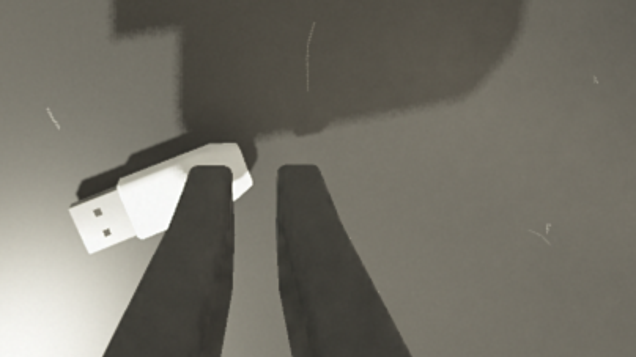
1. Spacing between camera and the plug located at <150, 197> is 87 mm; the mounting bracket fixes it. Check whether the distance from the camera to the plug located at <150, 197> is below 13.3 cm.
yes
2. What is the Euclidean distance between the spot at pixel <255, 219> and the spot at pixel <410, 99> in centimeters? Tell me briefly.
4 cm
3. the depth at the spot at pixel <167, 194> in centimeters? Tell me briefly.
8.8 cm.
